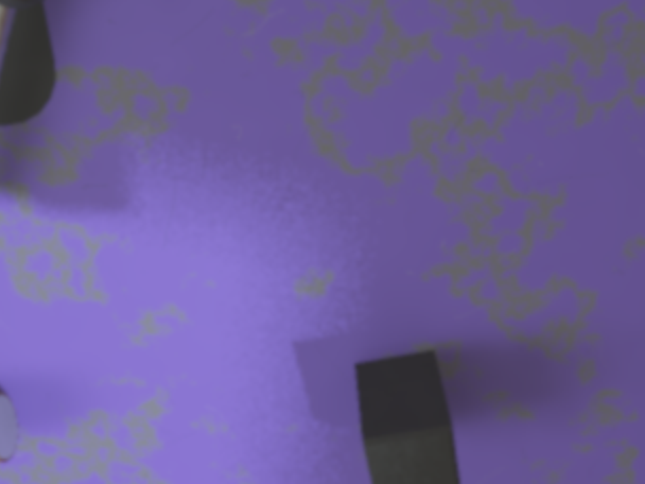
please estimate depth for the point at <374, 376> 0.239 m
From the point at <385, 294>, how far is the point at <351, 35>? 0.072 m
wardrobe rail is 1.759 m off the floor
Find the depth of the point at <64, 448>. 0.26 m
